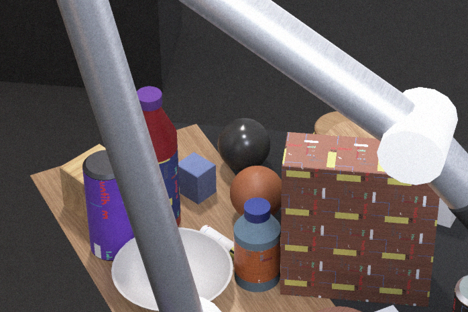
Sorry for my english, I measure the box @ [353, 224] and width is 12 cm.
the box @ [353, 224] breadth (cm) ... 12
